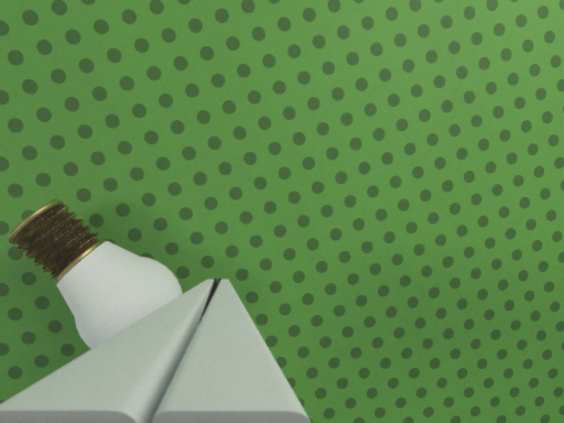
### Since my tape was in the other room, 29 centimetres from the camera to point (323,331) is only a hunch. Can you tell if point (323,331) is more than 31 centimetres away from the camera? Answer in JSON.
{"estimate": false}

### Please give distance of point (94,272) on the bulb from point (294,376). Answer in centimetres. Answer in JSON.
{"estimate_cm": 11.9}

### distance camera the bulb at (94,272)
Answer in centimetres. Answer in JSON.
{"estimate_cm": 14.4}

